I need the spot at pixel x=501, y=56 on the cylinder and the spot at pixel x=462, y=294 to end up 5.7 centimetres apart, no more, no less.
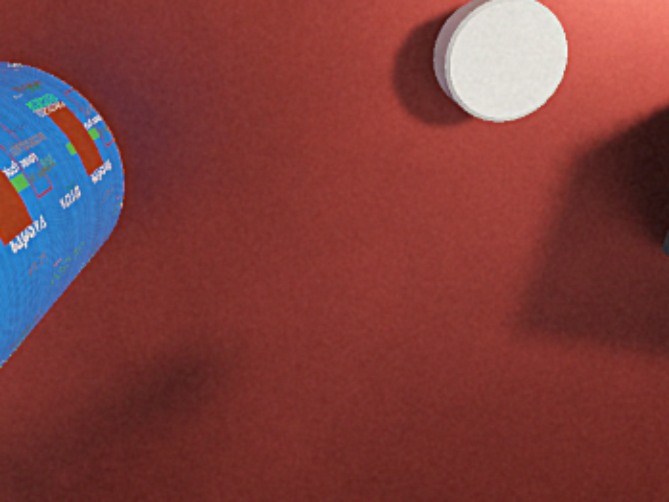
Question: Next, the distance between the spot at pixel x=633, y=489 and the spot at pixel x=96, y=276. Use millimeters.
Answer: 206 millimetres

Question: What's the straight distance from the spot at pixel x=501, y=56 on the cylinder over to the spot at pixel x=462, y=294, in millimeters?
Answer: 79 millimetres

